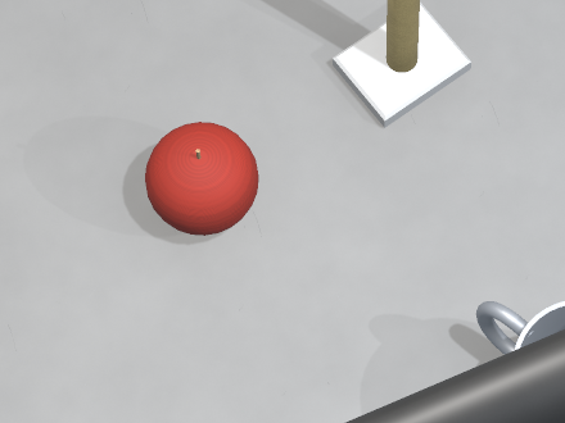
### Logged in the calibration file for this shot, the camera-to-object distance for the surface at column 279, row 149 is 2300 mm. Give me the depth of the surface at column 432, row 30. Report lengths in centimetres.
231.8 cm

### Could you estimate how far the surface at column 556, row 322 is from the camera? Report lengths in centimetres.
215 cm

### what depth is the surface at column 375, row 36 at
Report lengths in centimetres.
231.7 cm

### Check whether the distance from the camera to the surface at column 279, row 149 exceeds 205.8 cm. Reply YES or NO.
YES

